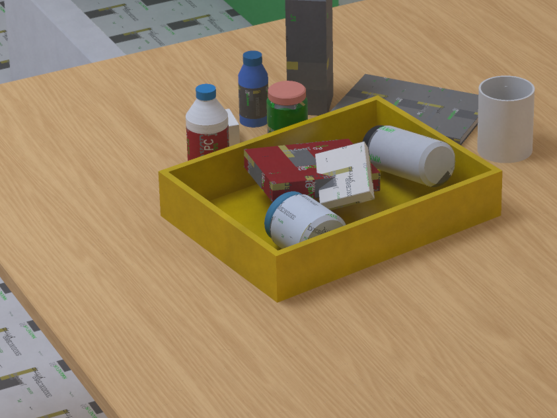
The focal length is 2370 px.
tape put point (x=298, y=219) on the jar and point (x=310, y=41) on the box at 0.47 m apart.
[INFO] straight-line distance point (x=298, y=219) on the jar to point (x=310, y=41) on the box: 0.47 m
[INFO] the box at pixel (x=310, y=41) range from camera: 3.73 m
